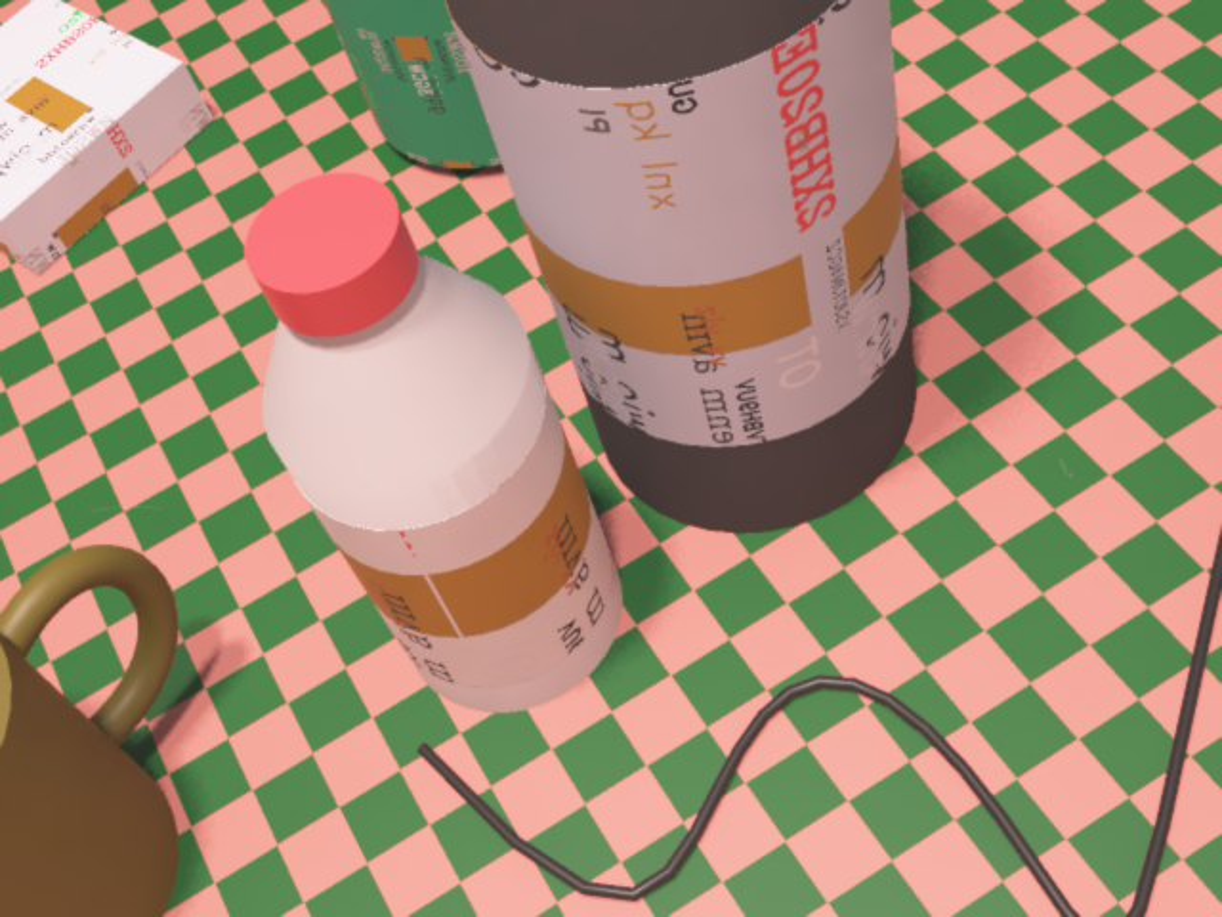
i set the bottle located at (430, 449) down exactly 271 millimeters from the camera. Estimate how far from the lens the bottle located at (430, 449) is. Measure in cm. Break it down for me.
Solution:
Distance from the camera ≈ 27.1 cm (given)
Answer: 27.1 cm
